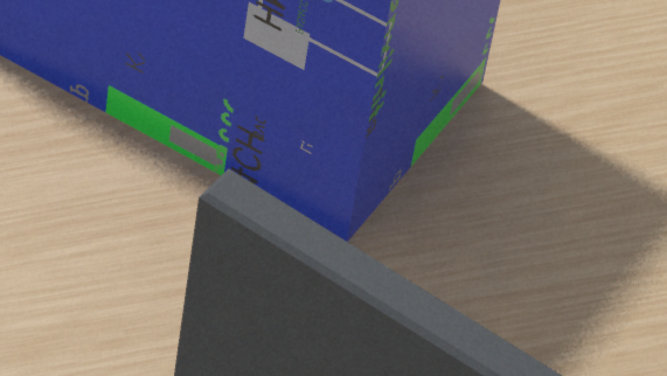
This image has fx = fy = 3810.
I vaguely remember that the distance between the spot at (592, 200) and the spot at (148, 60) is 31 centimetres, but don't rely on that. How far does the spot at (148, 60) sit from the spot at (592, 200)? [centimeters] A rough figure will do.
11
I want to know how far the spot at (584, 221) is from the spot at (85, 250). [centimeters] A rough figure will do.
12
